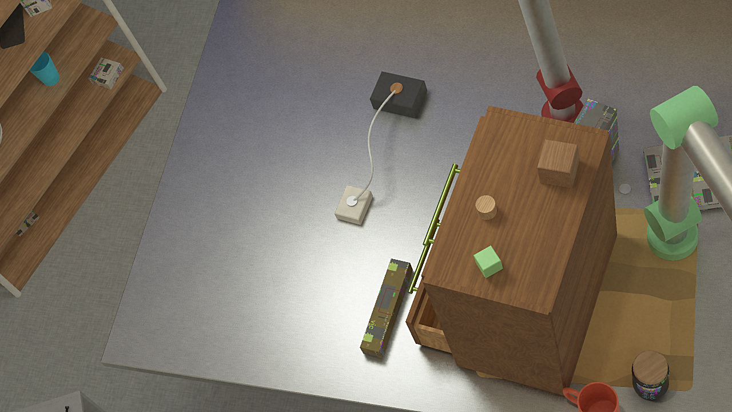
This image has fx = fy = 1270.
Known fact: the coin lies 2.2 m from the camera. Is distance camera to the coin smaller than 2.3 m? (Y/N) Y
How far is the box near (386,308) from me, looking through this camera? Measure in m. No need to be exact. It's 2.2 m away.
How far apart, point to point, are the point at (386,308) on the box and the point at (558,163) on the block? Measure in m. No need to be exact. I get 0.5 m.
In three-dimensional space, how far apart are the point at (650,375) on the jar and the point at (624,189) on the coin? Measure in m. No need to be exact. Straight line: 0.4 m.
